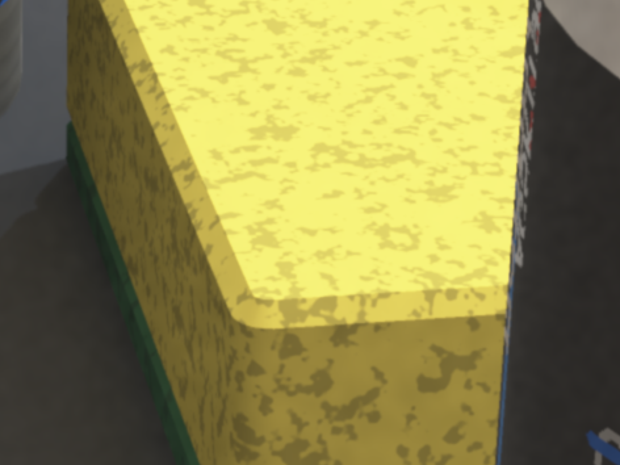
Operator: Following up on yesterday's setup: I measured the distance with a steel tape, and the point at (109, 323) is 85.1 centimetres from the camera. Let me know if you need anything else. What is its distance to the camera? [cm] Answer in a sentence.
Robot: I'll go with the given 85.1 centimetres.
